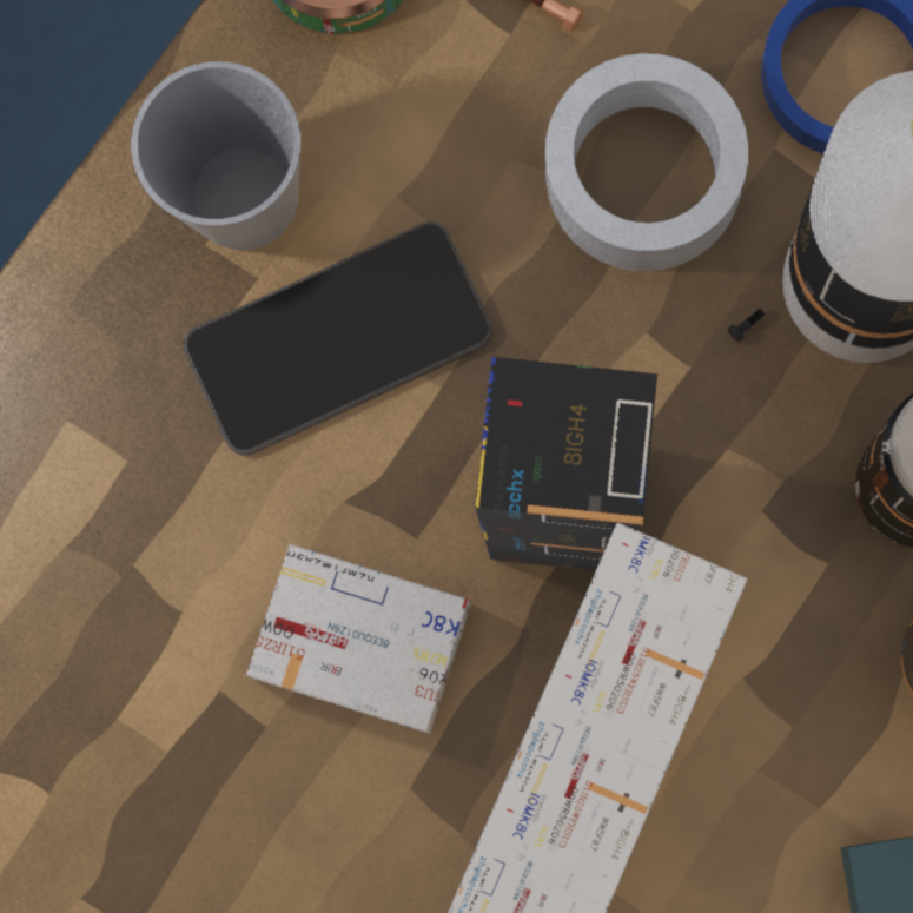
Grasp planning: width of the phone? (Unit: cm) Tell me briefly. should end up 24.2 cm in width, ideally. 7.4 cm wide.
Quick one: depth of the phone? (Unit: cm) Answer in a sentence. It's 132.3 cm away.
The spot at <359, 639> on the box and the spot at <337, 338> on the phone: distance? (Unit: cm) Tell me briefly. About 16.1 cm.
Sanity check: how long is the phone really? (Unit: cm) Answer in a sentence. That's around 15.1 cm.
